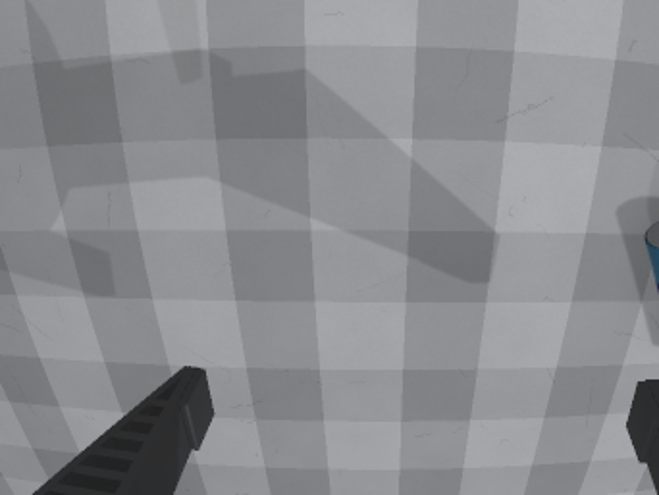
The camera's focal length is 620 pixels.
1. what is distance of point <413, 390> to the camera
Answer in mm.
Roughly 186mm from the viewpoint.
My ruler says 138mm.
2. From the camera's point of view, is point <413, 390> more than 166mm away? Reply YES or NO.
NO
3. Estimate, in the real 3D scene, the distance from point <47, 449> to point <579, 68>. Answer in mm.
Straight line: 167mm.
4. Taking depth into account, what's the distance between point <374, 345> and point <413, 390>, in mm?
I get 16mm.
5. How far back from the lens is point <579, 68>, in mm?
The camera is 98mm from point <579, 68>.
